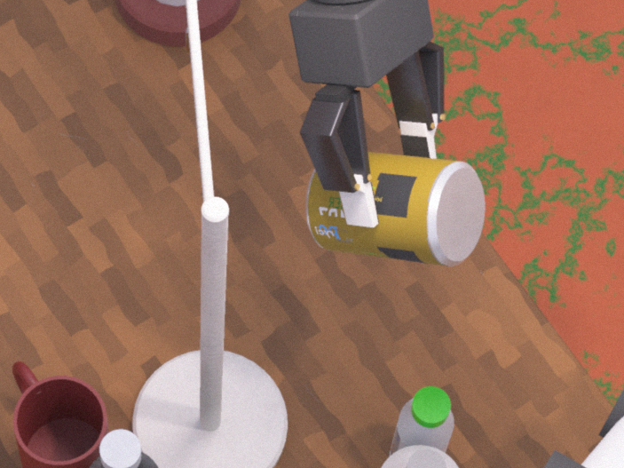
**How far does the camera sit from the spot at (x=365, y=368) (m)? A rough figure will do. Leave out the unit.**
2

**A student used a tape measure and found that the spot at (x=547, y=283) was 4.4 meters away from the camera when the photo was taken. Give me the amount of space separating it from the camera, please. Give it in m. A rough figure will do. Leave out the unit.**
4.4

